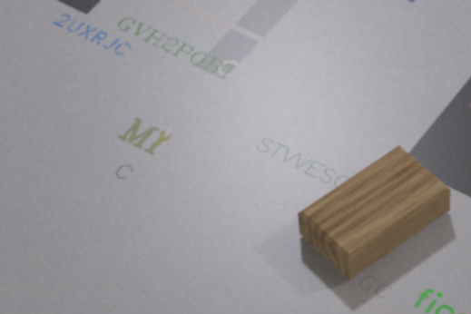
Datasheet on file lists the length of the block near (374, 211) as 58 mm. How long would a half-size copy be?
29 mm
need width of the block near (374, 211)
35 mm
